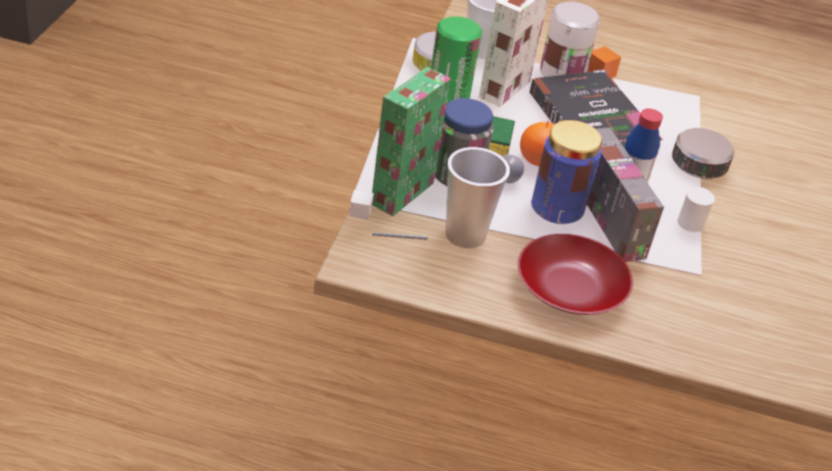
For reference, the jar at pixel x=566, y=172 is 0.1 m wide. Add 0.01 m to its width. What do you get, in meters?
0.11 m.
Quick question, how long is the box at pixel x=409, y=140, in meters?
Approximately 0.26 m.
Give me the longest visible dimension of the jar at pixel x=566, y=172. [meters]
Approximately 0.19 m.
